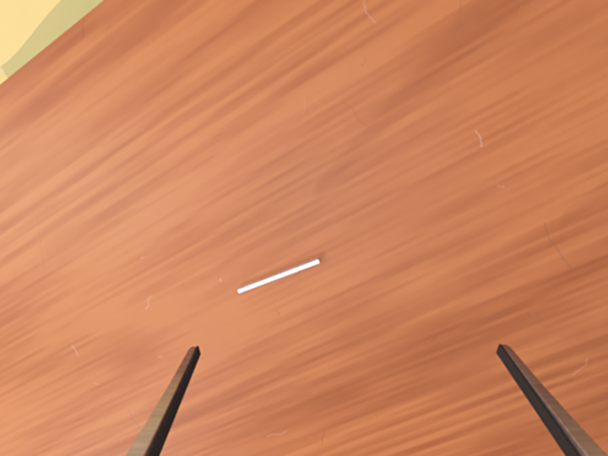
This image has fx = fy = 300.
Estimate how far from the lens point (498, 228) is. 12.9 centimeters
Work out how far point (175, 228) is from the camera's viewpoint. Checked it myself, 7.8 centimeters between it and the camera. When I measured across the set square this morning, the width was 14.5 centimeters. 7.8 centimeters
